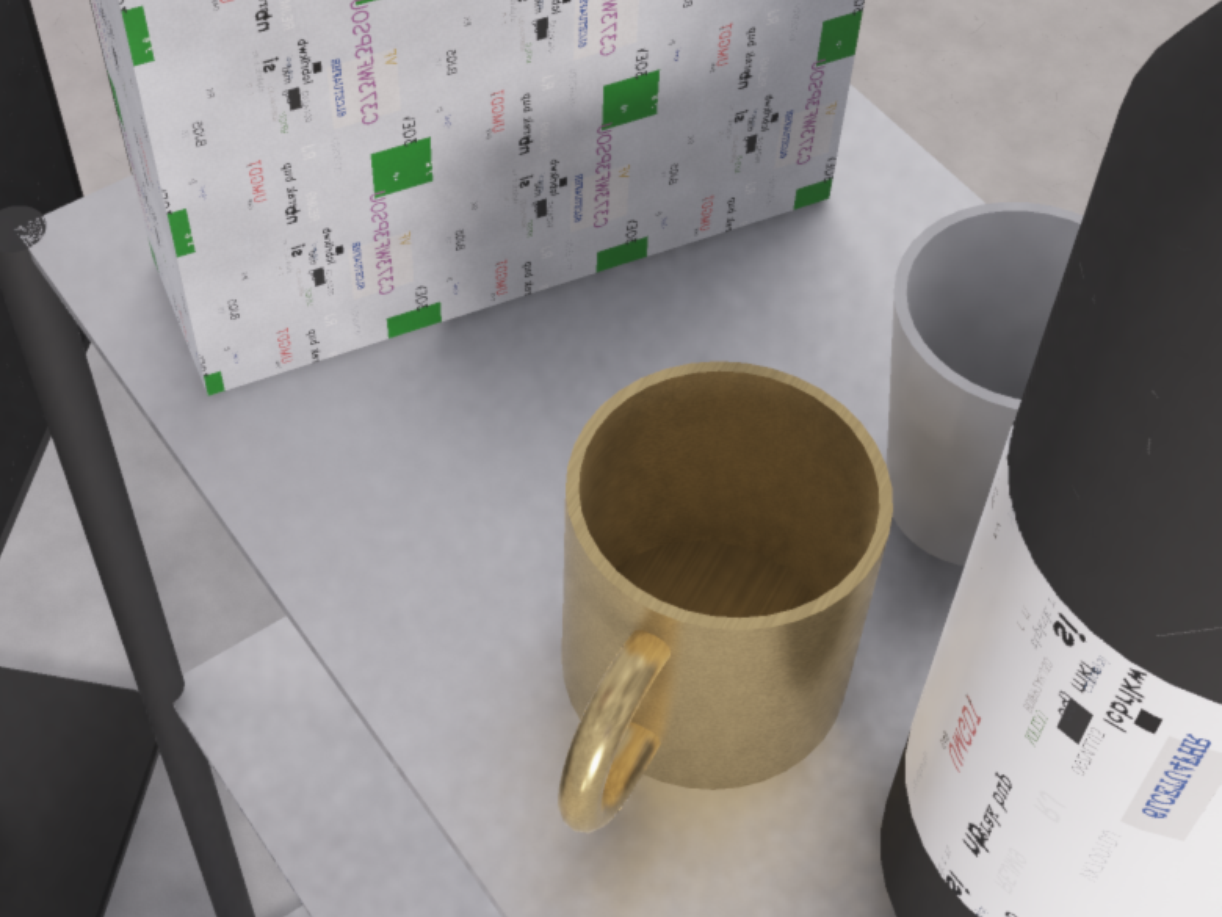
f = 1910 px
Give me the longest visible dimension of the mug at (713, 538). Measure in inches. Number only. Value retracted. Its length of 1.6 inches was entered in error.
4.1

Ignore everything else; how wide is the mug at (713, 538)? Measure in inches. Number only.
2.8

